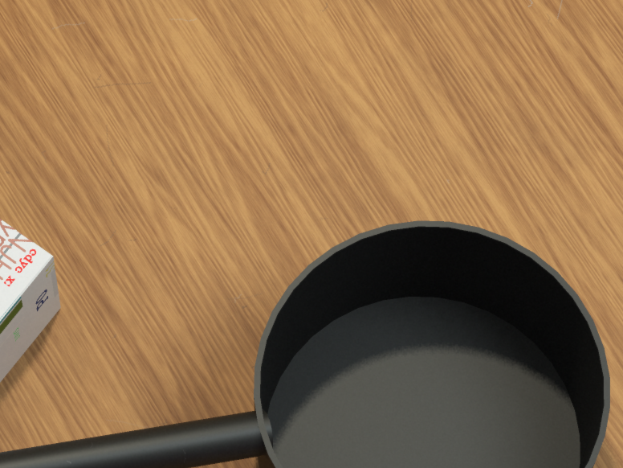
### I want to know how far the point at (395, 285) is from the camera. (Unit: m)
1.66

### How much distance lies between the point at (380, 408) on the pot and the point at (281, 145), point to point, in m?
0.15

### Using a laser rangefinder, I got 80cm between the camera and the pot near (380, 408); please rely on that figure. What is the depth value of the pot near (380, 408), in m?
0.8

